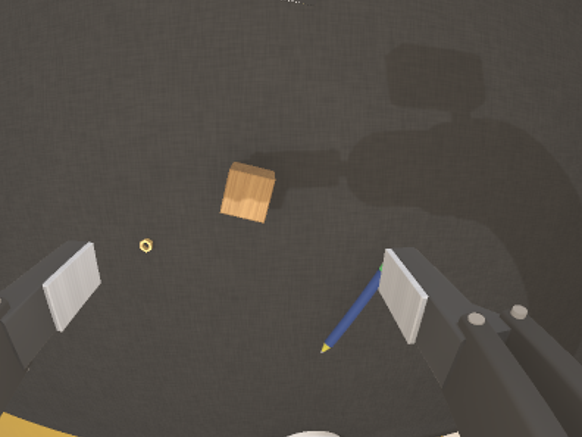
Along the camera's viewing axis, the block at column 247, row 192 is 218 millimeters out.
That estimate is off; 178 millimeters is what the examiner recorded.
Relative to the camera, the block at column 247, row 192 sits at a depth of 178 millimeters.
